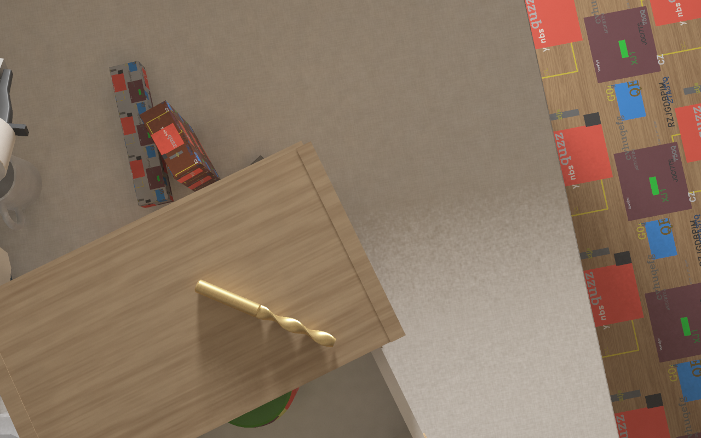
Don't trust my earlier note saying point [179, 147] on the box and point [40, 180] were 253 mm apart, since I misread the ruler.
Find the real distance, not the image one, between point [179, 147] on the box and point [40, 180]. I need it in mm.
300 mm

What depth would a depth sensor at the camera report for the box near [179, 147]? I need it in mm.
1120 mm

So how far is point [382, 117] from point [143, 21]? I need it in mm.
389 mm

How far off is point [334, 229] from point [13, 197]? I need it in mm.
751 mm

